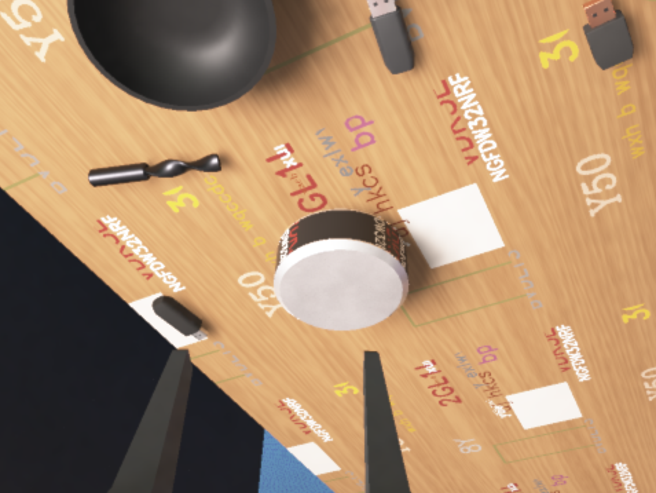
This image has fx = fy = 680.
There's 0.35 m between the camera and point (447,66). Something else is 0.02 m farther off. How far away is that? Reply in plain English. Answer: That would be 0.37 m.
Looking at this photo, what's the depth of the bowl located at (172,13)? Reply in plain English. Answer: The camera is 0.329 m from the bowl located at (172,13).
